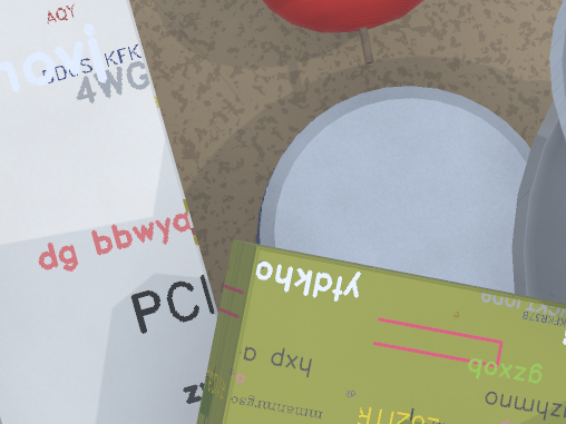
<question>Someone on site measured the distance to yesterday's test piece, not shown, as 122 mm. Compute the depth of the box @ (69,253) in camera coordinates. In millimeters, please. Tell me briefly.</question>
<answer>Close to 599 mm.</answer>
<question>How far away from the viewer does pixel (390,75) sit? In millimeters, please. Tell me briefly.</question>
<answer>Around 699 mm.</answer>
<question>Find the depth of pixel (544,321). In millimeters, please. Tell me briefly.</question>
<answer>It's roughly 567 mm from the lens.</answer>
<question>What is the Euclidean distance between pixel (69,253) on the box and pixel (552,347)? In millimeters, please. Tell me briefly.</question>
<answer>My estimate is 125 mm.</answer>
